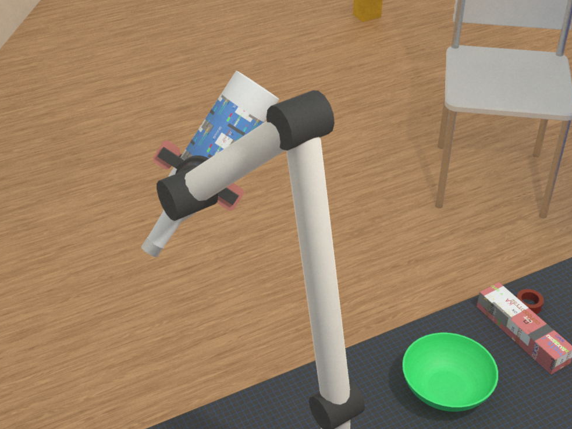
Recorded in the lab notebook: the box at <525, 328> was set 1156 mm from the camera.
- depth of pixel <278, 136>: 749 mm
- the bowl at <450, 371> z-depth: 1135 mm
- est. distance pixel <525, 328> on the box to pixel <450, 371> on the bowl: 122 mm
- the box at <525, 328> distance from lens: 1156 mm
